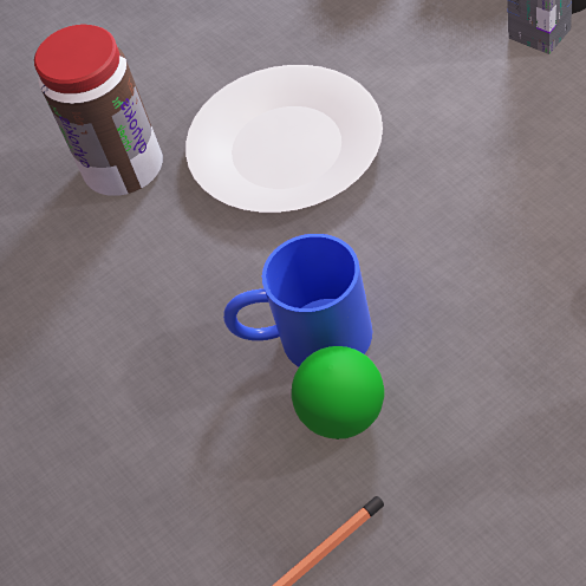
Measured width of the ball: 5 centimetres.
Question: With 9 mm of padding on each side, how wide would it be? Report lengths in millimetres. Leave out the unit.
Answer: 68

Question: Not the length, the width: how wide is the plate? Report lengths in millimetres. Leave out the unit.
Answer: 132

